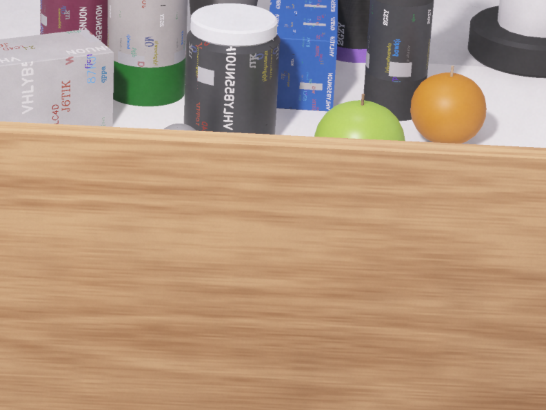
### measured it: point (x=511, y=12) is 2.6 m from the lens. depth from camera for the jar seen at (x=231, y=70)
2.25 m

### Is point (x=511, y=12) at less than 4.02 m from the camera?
yes

